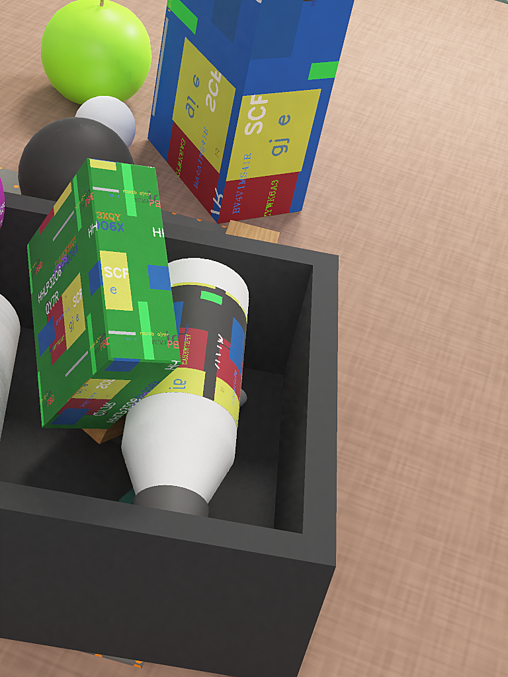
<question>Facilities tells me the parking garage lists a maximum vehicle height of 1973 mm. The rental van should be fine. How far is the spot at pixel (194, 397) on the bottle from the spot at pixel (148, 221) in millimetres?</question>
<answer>Approx. 72 mm</answer>
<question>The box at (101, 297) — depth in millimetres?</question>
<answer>Approx. 429 mm</answer>
